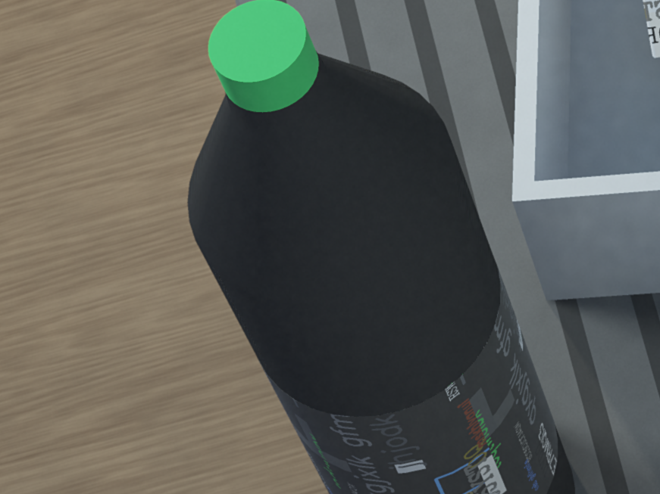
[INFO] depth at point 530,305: 113.6 cm
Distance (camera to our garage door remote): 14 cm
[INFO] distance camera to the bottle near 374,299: 88.8 cm
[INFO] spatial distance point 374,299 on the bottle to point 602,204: 20.7 cm
